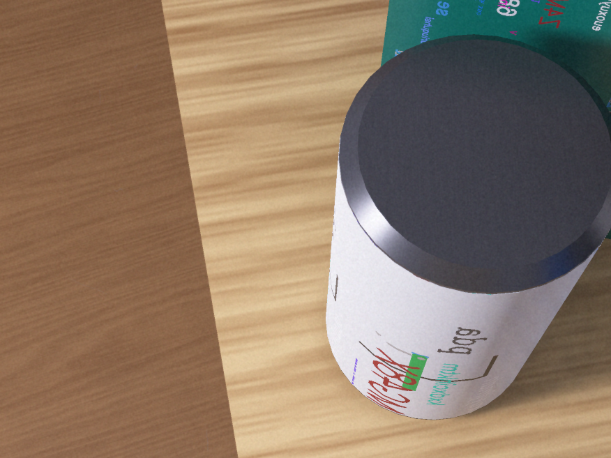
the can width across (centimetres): 7
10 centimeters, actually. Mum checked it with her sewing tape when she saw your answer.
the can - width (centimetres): 10
